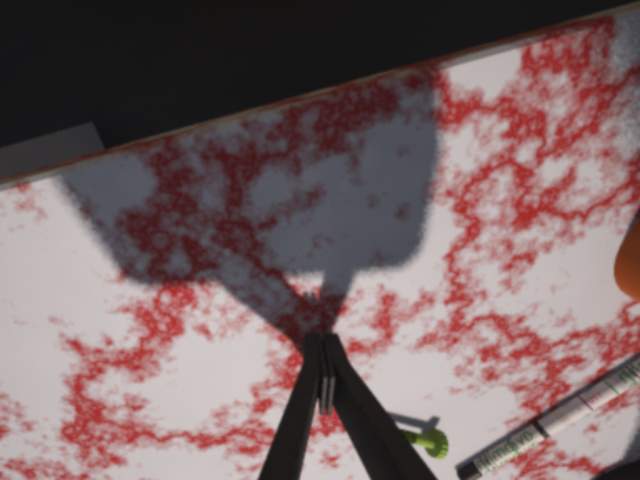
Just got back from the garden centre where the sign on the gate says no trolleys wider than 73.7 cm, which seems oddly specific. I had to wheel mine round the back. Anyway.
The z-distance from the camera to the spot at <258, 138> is 12.1 cm.
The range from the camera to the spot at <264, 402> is 17.6 cm.
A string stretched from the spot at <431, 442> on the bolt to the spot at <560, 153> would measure 15.2 cm.
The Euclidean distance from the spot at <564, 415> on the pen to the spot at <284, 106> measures 22 cm.
